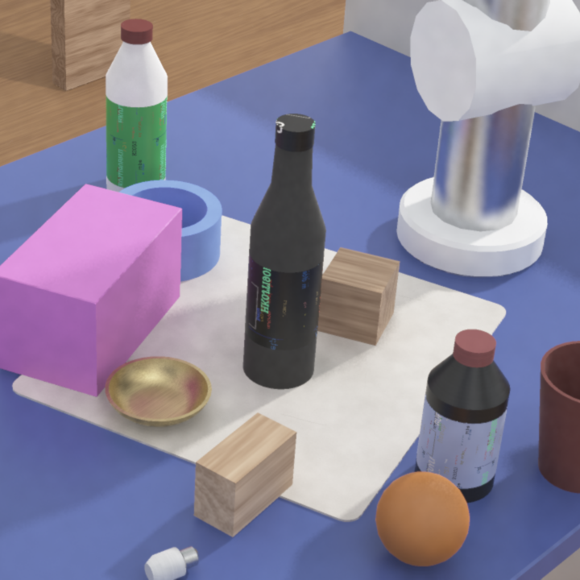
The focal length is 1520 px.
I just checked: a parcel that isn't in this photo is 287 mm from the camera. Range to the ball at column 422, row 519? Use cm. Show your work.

Real size ~ 6.5 cm
Endpoints: (375, 519), (469, 519)
Size in the image = 469 - 375 = 94 px
Distance = focal length * real size / size in the image = 1520 * 6.5 / 94 = 105.1 cm
